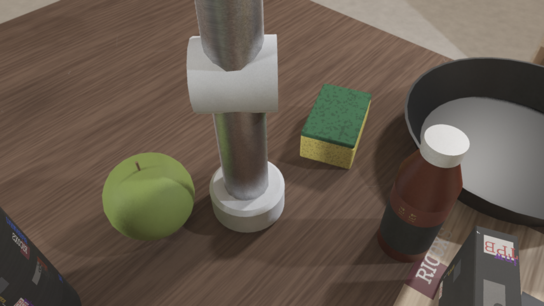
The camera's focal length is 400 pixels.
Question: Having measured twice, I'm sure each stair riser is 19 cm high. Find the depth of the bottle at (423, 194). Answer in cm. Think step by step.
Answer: Actual span ≈ 4.6 cm
Endpoints: (395, 177), (451, 207)
Span in the image = sqrt((451 - 395)^2 + (207 - 177)^2) = 64 px
Distance = focal length * actual span / span in the image = 400 * 4.6 / 64 = 28.7 cm
